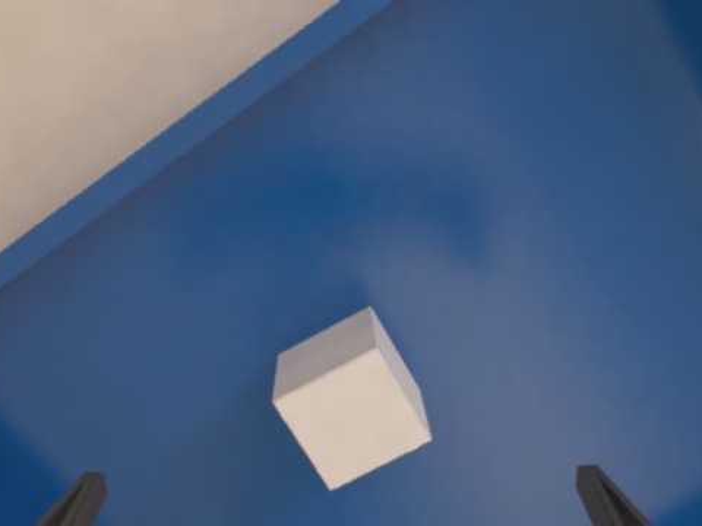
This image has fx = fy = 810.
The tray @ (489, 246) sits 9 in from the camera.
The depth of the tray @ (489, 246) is 9 in.
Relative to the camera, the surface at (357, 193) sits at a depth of 9 in.
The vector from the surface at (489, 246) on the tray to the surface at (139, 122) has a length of 4 in.
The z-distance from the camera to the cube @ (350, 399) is 8 in.
